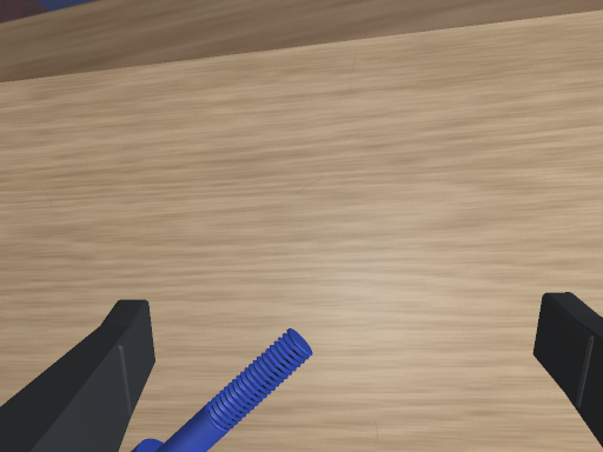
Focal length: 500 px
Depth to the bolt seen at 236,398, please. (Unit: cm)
16.1
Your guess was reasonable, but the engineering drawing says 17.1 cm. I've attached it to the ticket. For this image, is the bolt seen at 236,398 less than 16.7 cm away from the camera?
no
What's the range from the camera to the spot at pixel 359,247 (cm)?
18.5
